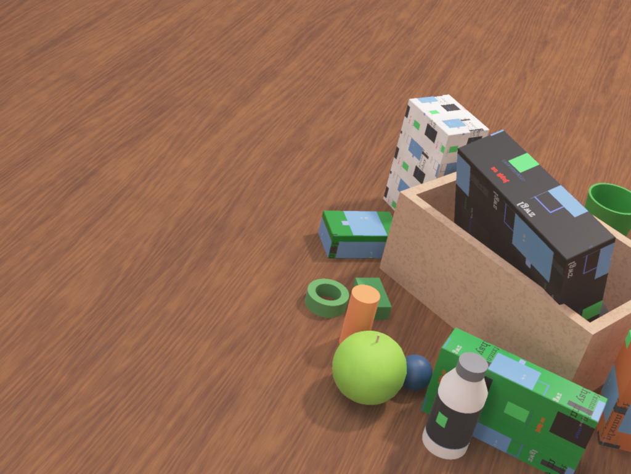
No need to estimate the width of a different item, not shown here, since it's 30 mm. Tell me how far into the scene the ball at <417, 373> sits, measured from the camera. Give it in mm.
1121

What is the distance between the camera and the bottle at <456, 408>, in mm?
1028

